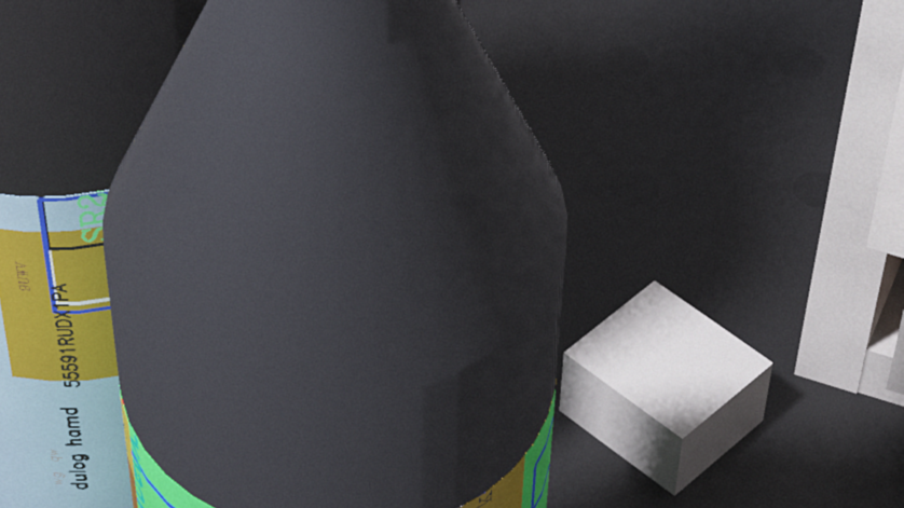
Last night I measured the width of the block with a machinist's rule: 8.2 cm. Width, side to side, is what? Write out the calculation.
Real size ~ 8.2 cm (from the question)
No estimate is needed, so the answer is 8.2 cm.
